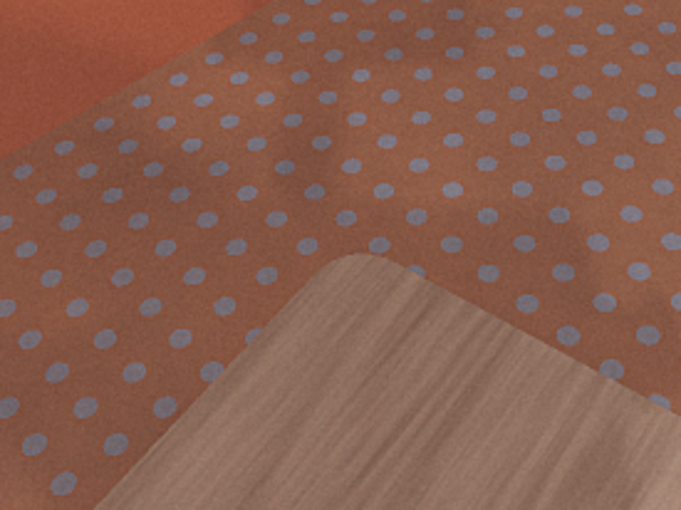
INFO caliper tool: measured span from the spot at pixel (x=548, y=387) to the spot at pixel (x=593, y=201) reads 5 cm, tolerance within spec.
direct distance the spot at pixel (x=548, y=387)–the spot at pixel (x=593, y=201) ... 5 cm
